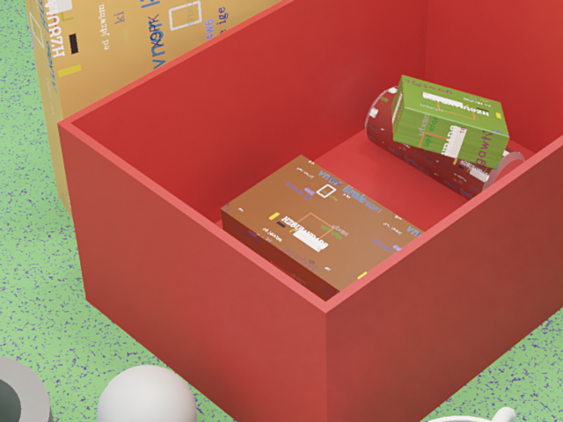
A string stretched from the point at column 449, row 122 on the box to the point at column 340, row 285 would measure 15.1 cm.
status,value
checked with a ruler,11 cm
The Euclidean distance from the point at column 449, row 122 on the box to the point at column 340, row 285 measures 11 cm.
